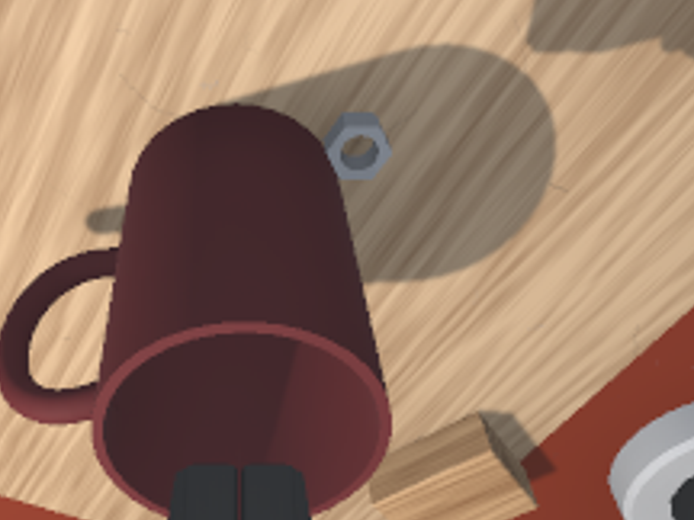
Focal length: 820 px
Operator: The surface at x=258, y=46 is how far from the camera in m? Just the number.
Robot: 0.26
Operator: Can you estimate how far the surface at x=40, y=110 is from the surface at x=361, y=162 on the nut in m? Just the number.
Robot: 0.11
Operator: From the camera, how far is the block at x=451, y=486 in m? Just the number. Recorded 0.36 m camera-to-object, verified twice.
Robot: 0.36
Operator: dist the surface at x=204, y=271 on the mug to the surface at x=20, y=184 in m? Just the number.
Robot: 0.12
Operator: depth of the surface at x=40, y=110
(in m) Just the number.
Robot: 0.26
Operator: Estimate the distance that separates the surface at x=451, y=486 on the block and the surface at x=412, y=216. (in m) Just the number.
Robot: 0.13
